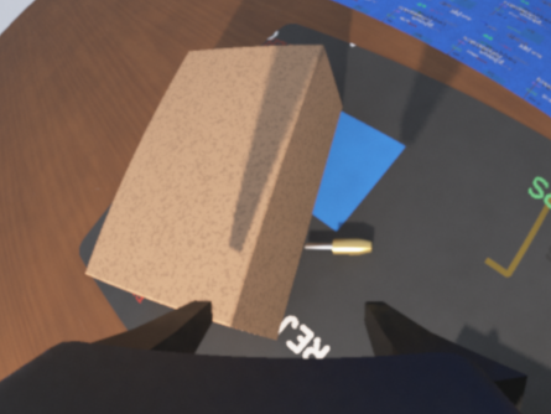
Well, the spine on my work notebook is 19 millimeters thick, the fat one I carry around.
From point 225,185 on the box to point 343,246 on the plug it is 77 millimeters.
